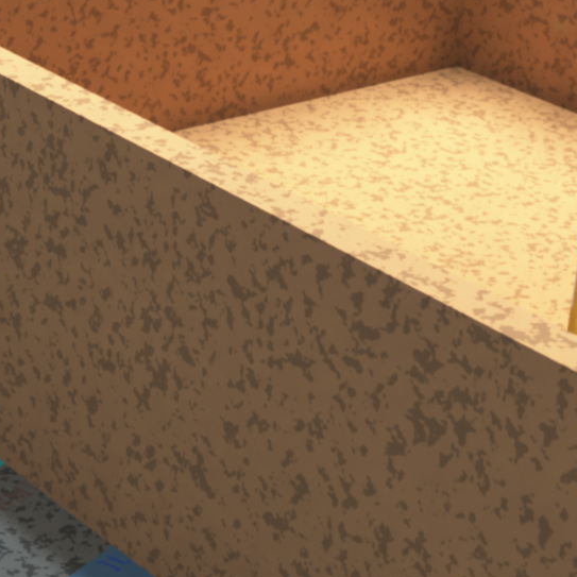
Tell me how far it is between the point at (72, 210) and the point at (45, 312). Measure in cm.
3.7 centimeters
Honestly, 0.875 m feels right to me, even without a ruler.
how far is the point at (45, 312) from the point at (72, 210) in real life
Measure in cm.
3.7 centimeters
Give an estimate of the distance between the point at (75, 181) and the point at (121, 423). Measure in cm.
6.6 centimeters
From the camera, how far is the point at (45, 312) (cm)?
52.5 centimeters
